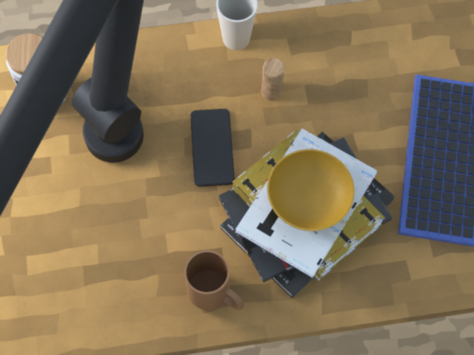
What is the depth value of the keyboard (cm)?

149 cm

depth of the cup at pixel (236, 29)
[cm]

151 cm

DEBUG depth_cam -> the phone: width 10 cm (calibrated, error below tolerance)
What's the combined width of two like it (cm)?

20 cm

